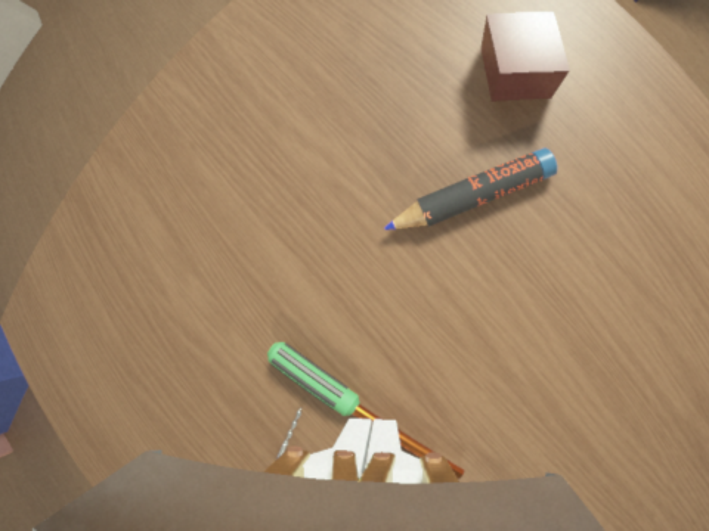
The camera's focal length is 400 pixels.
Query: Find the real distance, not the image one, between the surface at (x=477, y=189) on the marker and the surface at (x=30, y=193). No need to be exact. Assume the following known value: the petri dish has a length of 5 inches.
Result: 77 inches
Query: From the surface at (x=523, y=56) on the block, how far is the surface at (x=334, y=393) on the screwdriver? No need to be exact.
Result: 8 inches
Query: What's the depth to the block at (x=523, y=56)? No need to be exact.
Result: 7 inches
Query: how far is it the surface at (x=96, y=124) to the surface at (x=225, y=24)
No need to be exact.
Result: 57 inches
